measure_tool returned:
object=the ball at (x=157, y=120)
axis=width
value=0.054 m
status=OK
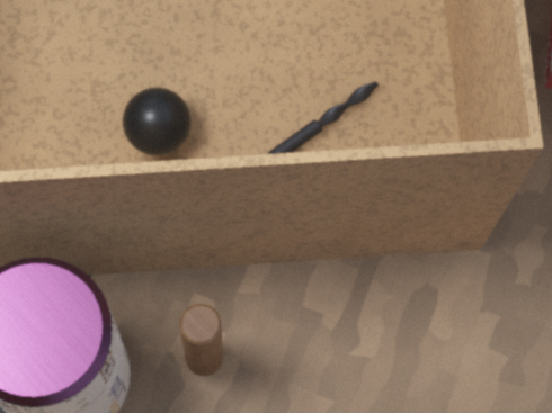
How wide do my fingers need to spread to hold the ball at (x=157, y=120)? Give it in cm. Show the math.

Real size = 5.4 cm (from the question)
So the width is 5.4 cm.
